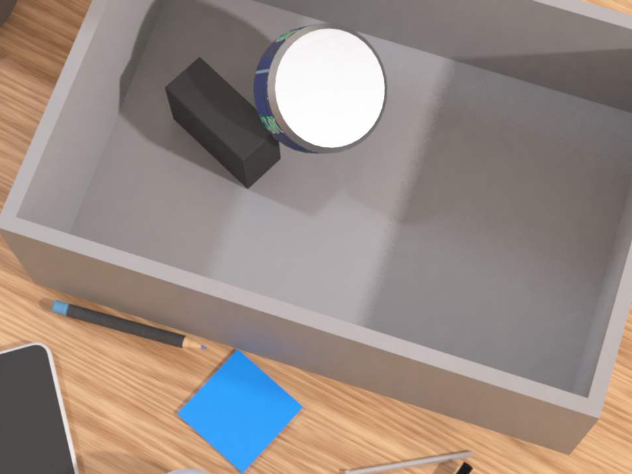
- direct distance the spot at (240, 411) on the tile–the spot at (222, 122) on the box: 19.3 cm.
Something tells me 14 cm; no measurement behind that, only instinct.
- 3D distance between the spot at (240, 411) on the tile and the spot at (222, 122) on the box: 19.3 cm.
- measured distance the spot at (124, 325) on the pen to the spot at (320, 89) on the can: 20.7 cm.
